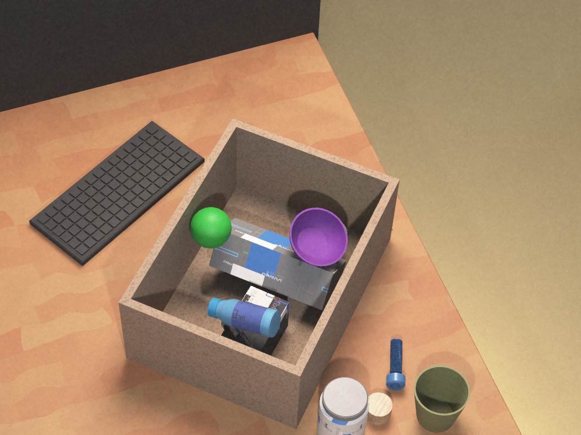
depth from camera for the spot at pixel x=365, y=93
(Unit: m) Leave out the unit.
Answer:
3.37
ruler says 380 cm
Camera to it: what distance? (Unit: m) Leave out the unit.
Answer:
3.8
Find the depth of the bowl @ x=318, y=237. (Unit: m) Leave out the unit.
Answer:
2.47
